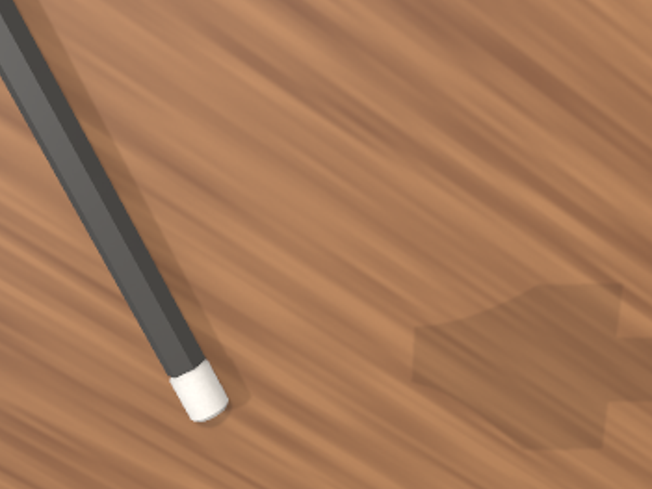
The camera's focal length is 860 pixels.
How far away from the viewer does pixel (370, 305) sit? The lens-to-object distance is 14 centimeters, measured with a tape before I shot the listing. 14 centimeters
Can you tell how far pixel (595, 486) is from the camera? about 14.8 centimeters
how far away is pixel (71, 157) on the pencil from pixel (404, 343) about 5.9 centimeters
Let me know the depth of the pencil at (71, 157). about 12.7 centimeters
